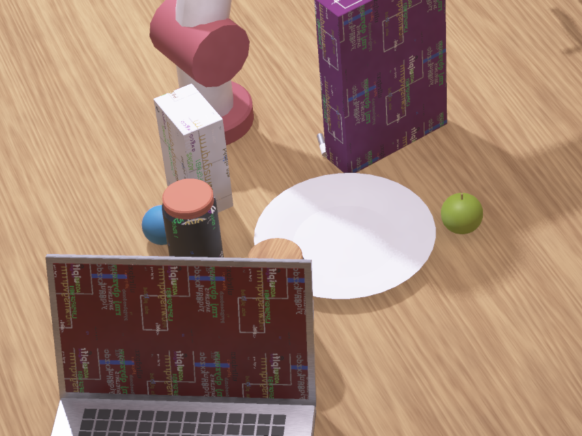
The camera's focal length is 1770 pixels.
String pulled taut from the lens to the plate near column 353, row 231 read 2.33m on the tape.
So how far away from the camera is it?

2.33m

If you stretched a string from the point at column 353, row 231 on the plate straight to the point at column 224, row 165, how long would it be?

Around 0.19m

